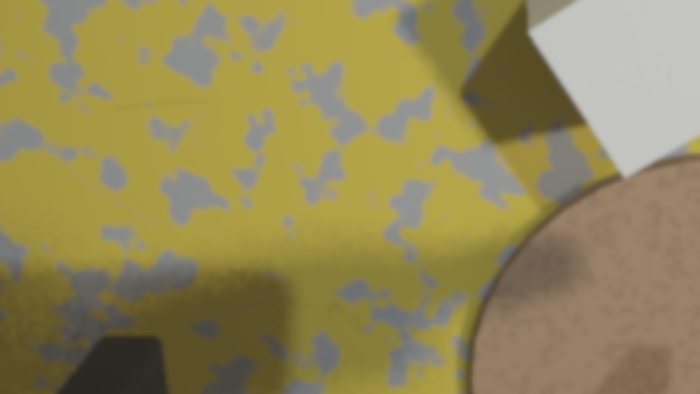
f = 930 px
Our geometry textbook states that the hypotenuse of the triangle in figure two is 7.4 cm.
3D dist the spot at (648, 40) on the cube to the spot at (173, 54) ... 8.4 cm.
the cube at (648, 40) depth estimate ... 12.7 cm.
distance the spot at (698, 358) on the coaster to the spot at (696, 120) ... 6.1 cm.
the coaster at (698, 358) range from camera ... 17.2 cm.
